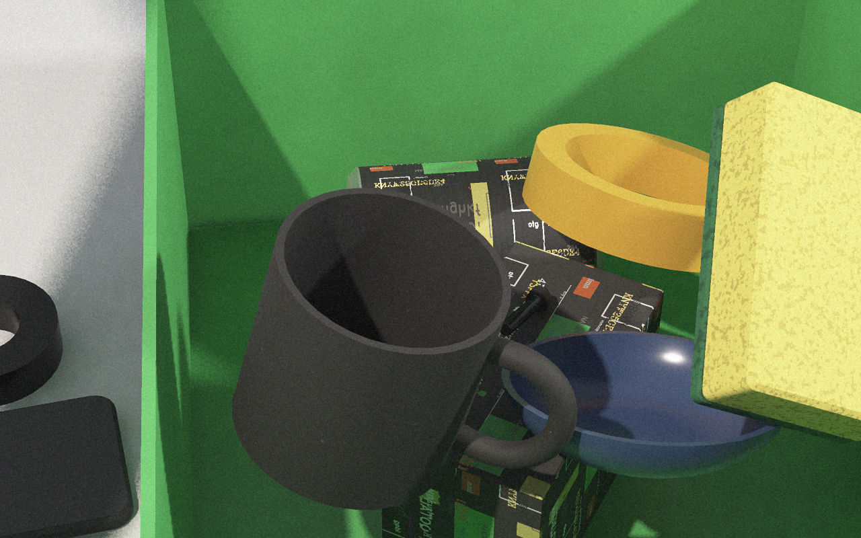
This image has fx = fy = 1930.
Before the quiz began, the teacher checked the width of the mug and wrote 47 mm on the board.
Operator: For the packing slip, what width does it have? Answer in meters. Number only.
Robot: 0.047
